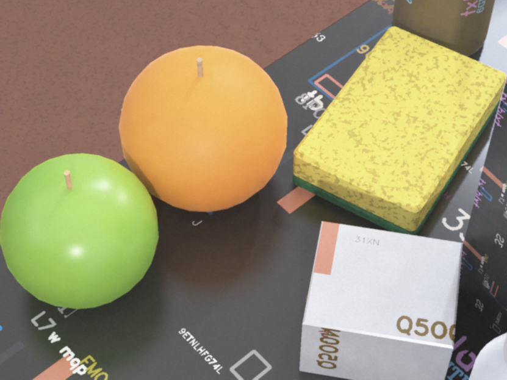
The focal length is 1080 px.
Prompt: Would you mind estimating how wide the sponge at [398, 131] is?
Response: Around 7 cm.

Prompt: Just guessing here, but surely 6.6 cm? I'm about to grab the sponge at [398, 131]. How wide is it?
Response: Around 7 cm.

